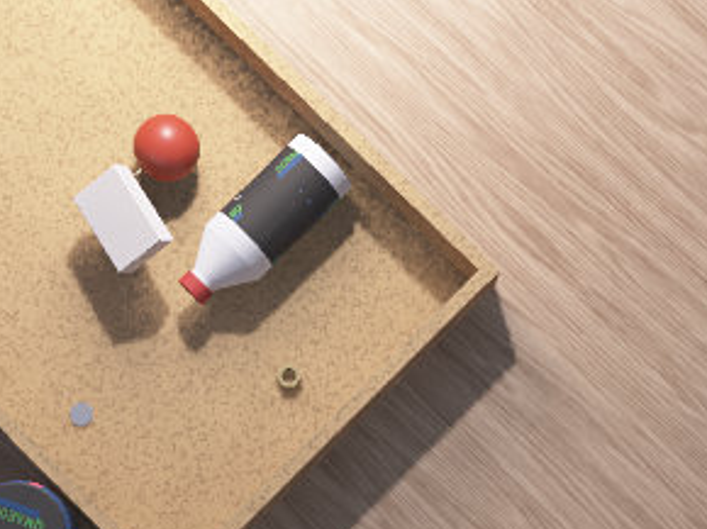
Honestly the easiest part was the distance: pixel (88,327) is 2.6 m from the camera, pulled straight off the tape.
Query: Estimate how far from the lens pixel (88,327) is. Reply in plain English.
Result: You said it's 2.6 m.
